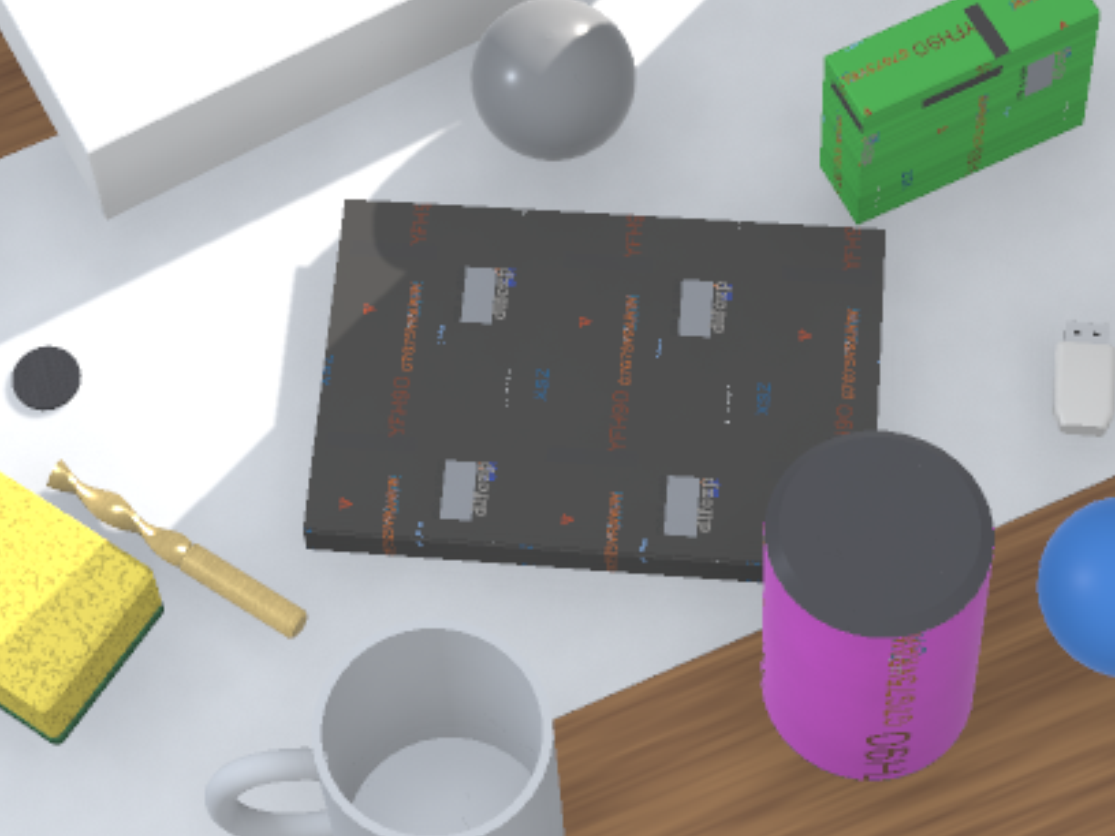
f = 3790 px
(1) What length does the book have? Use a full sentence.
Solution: Along its longest axis, the book measures 18.2 centimeters.
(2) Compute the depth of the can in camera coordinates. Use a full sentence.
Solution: The camera sees the can at a depth of 109.4 centimeters.
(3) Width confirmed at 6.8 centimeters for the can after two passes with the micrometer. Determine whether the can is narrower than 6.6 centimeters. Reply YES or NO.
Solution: NO.
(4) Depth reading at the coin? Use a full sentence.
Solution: The coin sits 137.5 centimeters from the camera.
